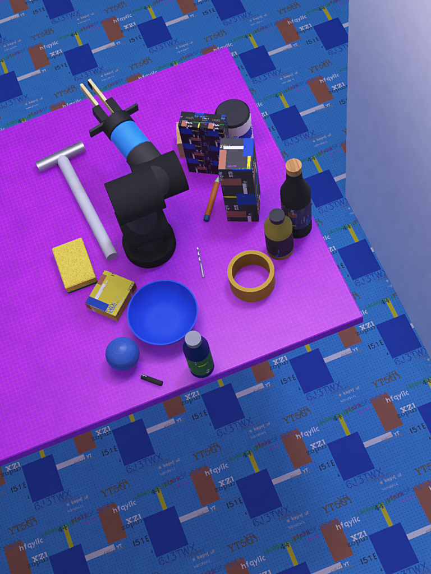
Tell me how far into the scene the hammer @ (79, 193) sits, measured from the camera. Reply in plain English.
2.18 meters, roughly.

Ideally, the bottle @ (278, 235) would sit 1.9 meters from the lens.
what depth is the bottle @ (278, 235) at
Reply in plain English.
About 2 meters.

